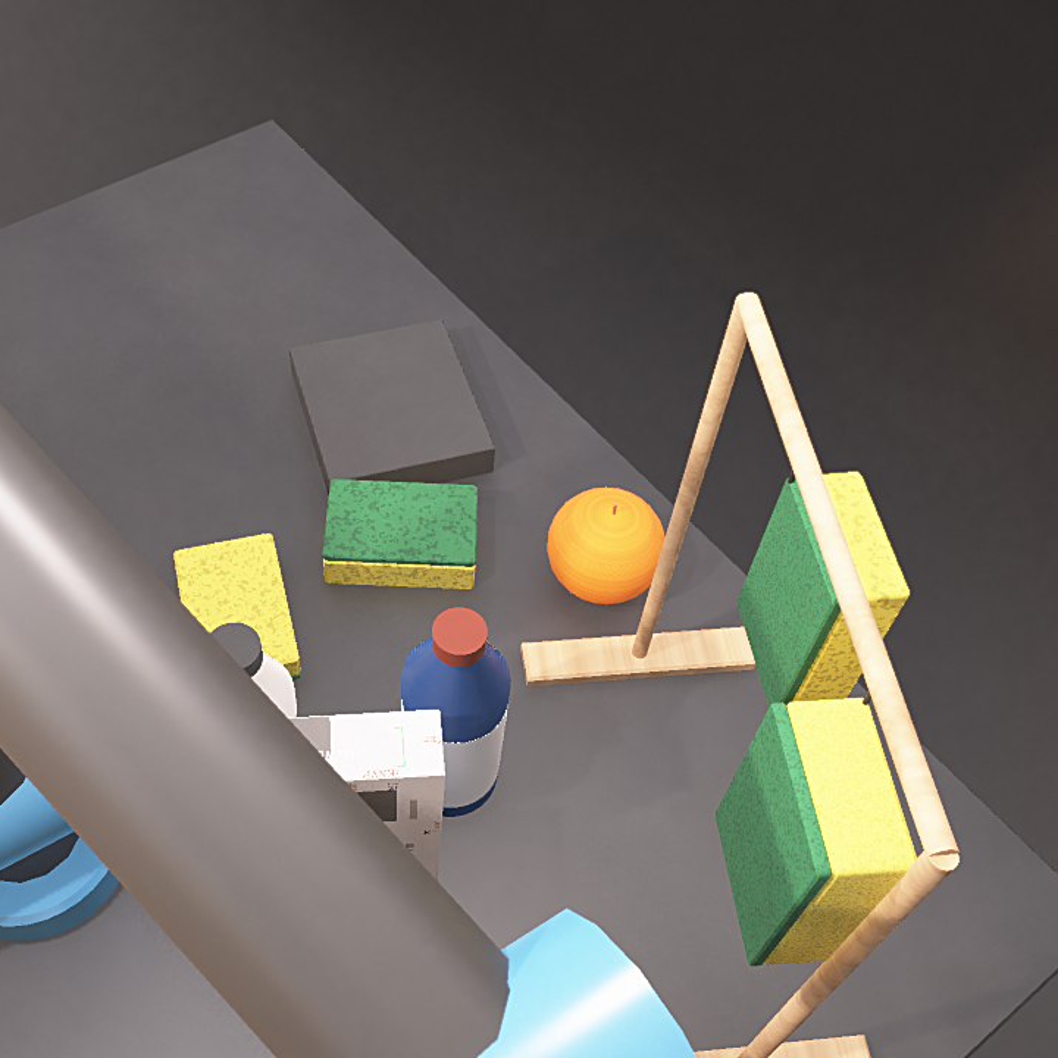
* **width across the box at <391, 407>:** 13 cm
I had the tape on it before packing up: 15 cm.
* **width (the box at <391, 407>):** 15 cm
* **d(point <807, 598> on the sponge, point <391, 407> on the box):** 55 cm
